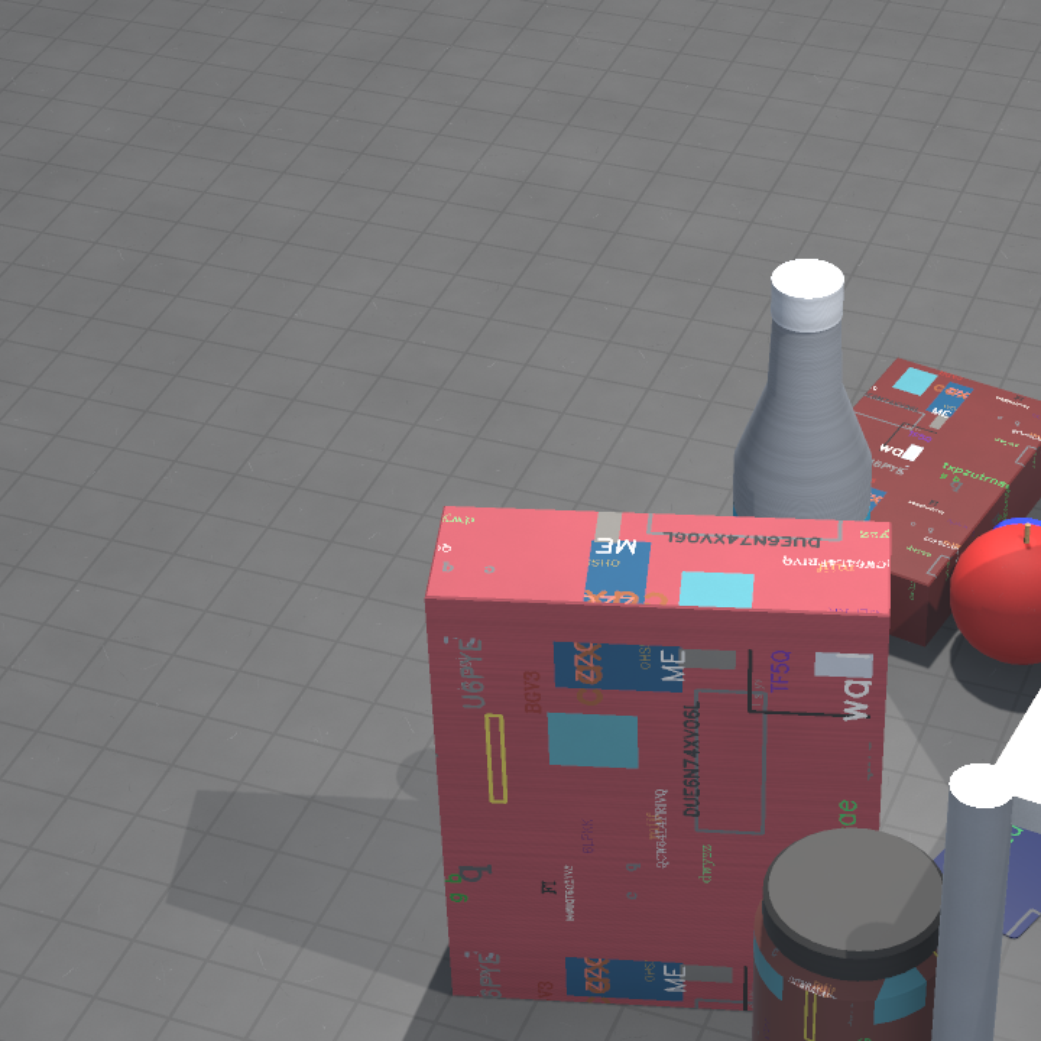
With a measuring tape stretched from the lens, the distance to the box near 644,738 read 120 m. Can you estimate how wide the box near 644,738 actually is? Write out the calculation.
120 m can't be right, so I'll go by the picture.
Distance ≈ 115.0 cm
Endpoints: (435, 752), (880, 768)
Apparent size = √((880 - 435)² + (768 - 752)²) = 445 px
Focal length ≈ 3000 px
Actual size = distance × apparent size / focal length = 115.0 × 445 / 3000 = 17.1 cm
